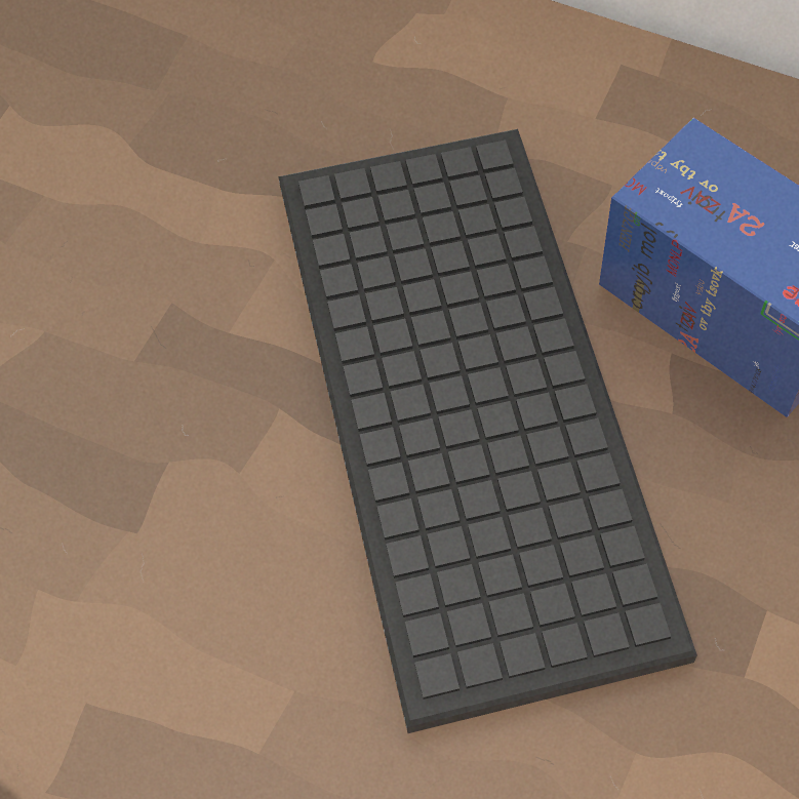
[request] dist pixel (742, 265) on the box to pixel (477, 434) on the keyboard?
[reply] Estimated: 14.4 cm.
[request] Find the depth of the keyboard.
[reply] About 67.1 cm.
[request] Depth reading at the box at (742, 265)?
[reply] Estimated at 64.7 cm.
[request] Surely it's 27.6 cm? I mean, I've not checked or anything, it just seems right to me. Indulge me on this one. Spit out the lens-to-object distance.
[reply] Maybe 64.7 cm.
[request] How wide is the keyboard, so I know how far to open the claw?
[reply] Approximately 13 cm.
